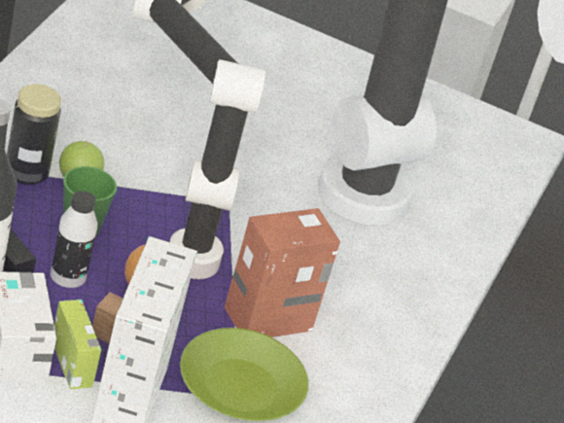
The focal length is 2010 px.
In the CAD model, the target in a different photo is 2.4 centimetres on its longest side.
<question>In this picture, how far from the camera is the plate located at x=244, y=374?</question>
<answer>256 centimetres</answer>
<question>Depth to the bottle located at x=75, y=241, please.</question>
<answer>257 centimetres</answer>
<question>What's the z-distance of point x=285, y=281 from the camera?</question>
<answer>256 centimetres</answer>
